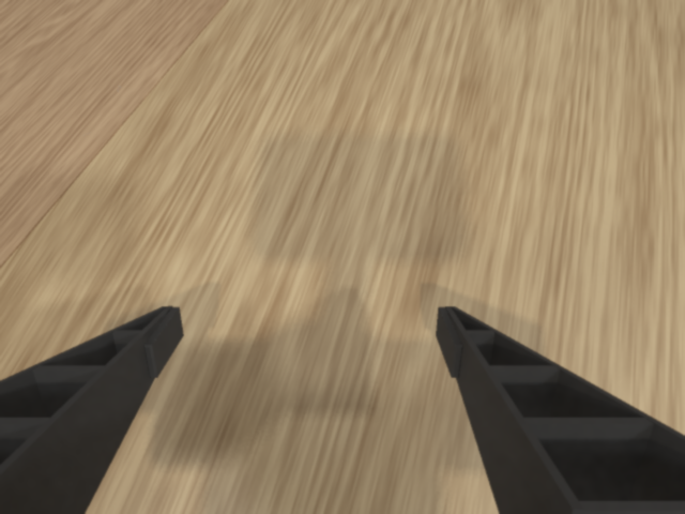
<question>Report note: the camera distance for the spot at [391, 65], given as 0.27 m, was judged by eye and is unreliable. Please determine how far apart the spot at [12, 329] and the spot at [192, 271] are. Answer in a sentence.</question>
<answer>Going straight from the spot at [12, 329] to the spot at [192, 271] covers 0.074 m.</answer>
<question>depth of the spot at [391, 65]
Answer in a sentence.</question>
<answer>The spot at [391, 65] sits 0.235 m from the camera.</answer>
